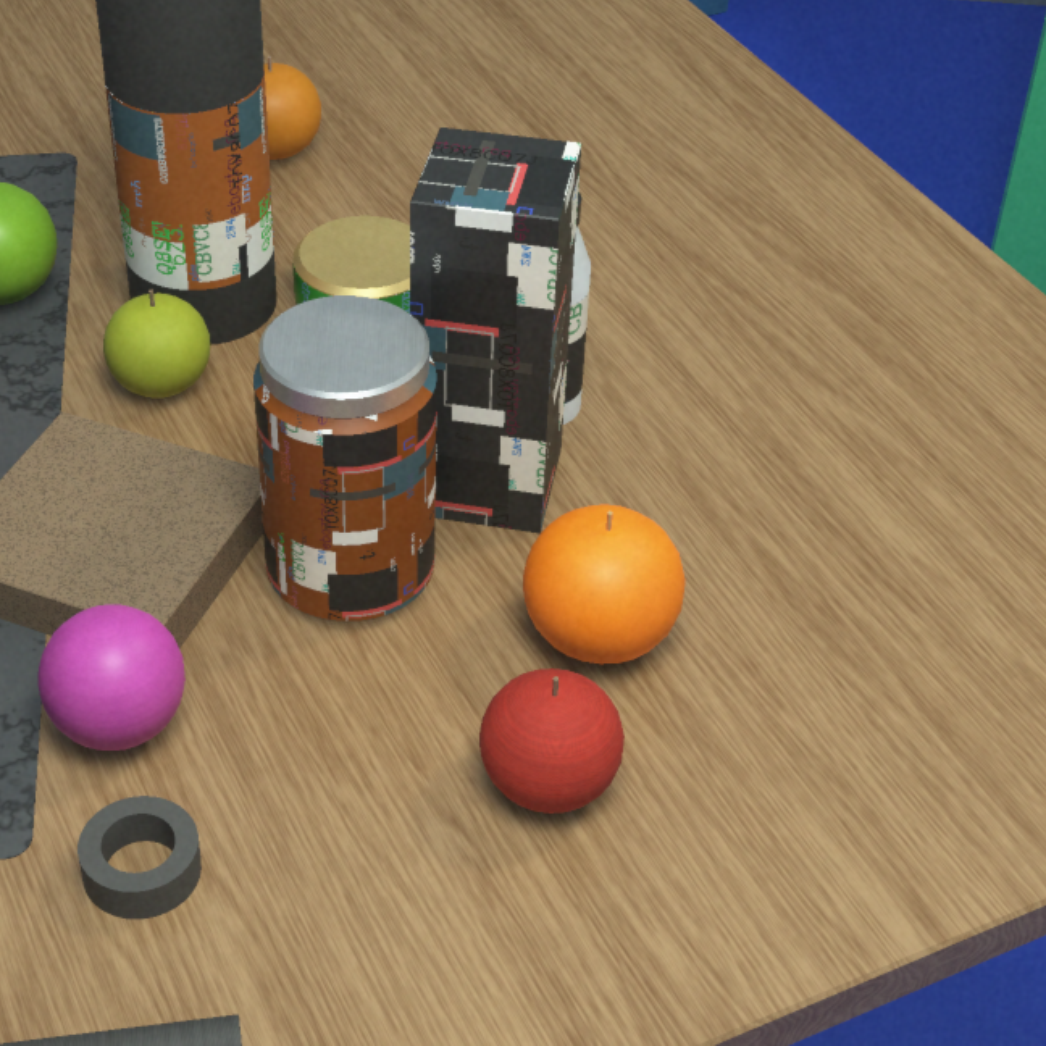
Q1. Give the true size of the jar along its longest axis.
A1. 160 millimetres

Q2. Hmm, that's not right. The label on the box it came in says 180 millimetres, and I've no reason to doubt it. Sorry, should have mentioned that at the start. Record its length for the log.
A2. 180 millimetres

